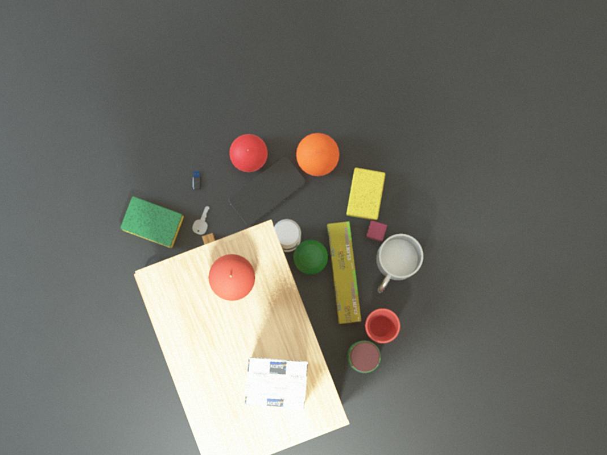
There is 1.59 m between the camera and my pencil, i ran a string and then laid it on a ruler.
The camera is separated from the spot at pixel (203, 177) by 2.93 m.
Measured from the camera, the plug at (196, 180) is 2.92 m away.
